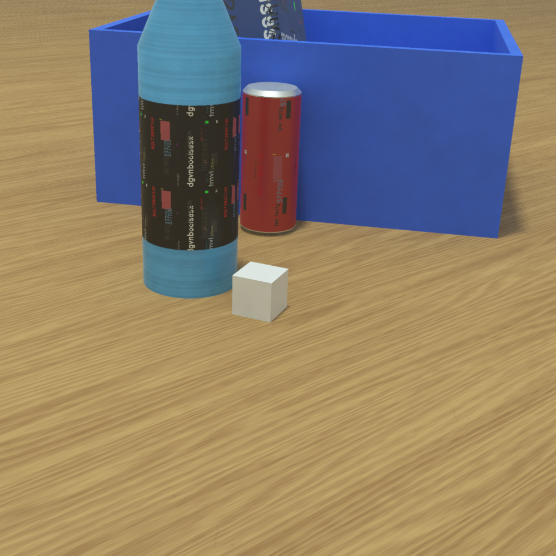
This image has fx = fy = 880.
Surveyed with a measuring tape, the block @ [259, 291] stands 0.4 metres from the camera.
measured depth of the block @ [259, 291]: 0.4 metres
